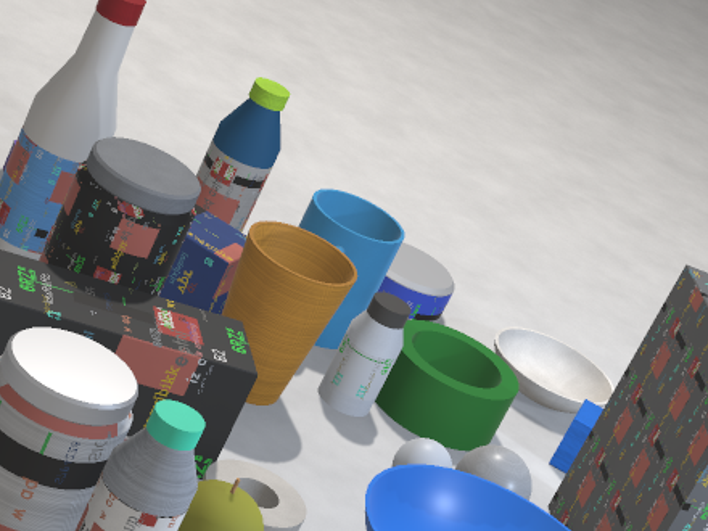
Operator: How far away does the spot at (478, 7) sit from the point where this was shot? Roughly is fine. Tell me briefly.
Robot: Close to 271 cm.
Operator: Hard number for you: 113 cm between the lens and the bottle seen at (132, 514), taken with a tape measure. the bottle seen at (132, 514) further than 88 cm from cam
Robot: yes
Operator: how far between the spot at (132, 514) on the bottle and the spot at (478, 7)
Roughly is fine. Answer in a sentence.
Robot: It comes to 168 cm.
